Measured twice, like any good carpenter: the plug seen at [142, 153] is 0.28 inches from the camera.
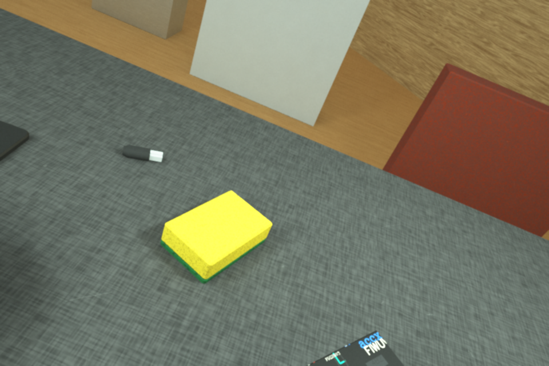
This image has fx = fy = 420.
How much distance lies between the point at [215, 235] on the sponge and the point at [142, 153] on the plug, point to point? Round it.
I'd say 6 inches.

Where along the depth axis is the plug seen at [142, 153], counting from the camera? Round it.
That 0.28 inches doesn't fit this picture. I'd estimate 20 inches.

